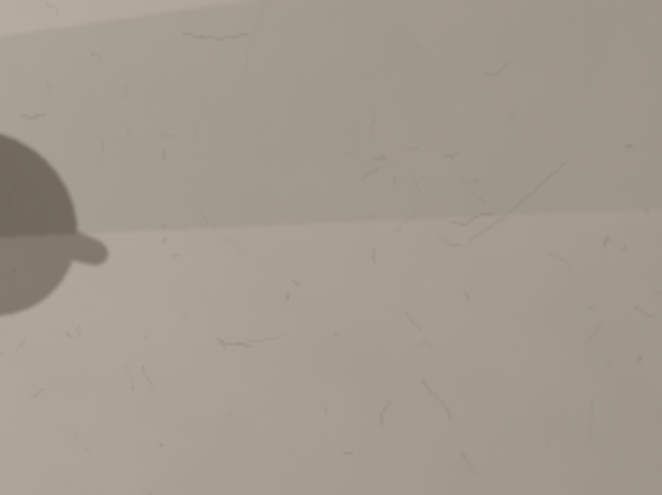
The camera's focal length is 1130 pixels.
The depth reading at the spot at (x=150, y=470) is 0.473 meters.
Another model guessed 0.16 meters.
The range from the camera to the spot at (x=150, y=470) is 0.473 meters.
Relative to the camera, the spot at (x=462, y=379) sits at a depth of 0.46 meters.
